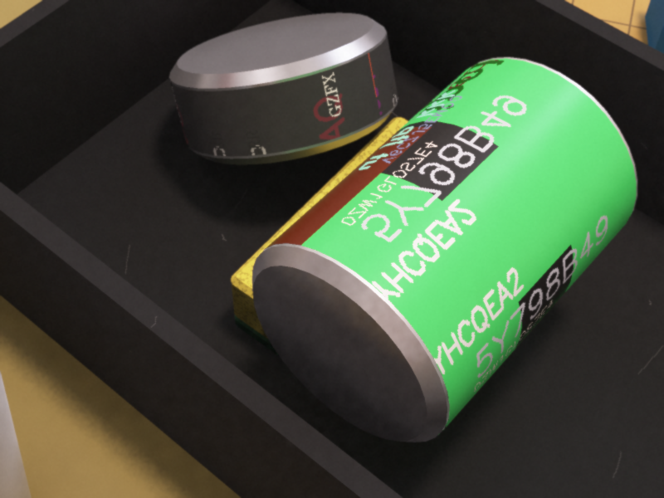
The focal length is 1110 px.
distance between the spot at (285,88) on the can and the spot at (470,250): 0.114 m.
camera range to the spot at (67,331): 0.388 m.
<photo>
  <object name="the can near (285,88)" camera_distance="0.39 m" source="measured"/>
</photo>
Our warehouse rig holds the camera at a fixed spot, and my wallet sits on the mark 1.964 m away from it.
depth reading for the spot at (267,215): 0.441 m.
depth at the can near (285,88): 0.39 m.
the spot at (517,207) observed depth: 0.318 m.
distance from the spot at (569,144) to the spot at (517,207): 0.03 m.
